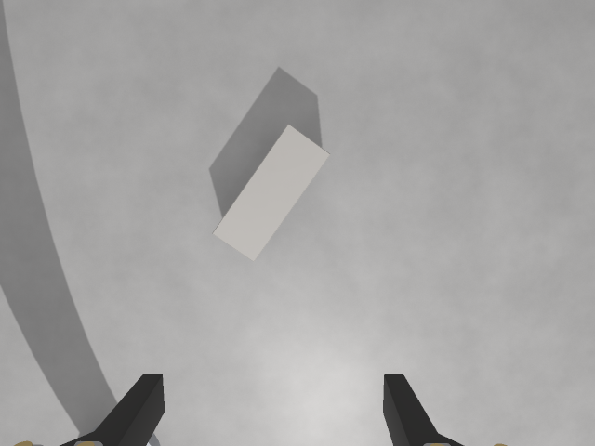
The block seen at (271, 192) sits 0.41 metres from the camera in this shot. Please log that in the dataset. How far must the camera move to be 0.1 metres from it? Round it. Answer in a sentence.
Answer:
It works out to 0.31 metres.
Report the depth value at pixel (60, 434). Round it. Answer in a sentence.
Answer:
Seen from the camera, pixel (60, 434) lies at a depth of 0.52 metres.
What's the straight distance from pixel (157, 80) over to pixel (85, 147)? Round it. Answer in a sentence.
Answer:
In the real scene, pixel (157, 80) and pixel (85, 147) are separated by 0.11 metres, point to point.
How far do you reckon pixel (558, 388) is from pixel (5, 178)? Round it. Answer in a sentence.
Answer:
From pixel (558, 388) to pixel (5, 178) it is 0.72 metres.
